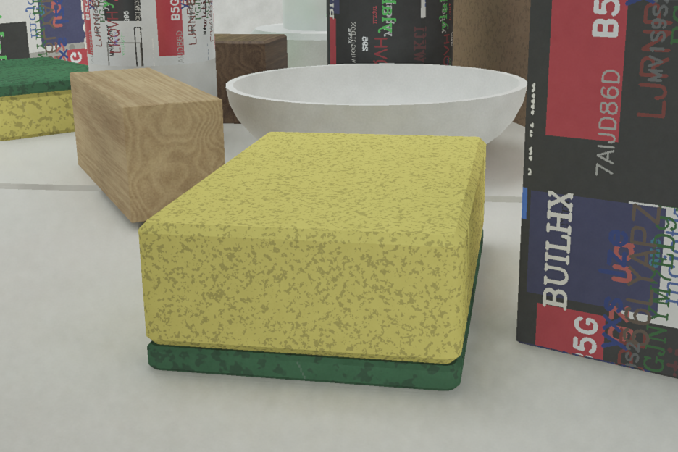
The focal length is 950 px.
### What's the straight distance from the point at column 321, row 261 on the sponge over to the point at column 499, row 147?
~25.6 centimetres

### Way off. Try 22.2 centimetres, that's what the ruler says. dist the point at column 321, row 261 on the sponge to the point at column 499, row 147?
22.2 centimetres

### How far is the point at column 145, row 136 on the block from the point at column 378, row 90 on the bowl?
~14.9 centimetres

